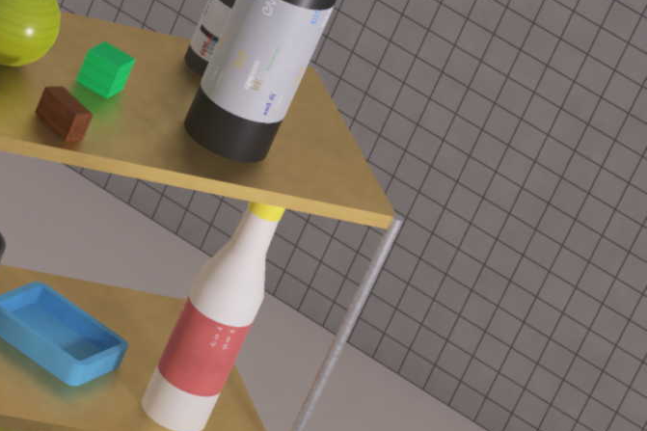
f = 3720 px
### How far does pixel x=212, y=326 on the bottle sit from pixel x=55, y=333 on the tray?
About 0.18 m.

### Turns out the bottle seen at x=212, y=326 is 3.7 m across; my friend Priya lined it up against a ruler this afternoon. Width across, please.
Roughly 0.06 m. The 3.7 m figure must have the wrong number or unit.

